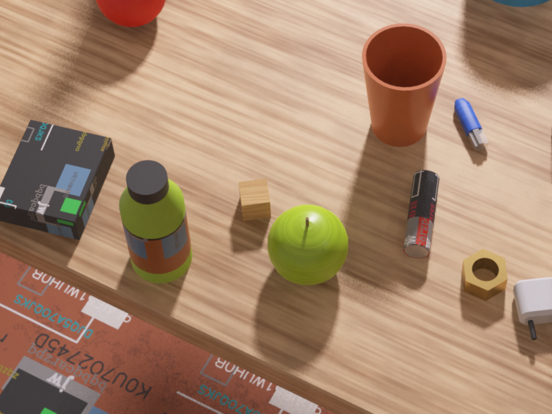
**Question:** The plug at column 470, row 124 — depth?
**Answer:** 1199 millimeters

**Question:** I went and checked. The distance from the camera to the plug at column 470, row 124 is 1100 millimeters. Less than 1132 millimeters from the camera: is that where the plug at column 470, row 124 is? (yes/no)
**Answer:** yes

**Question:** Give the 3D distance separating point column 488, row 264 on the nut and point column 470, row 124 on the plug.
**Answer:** 120 millimeters

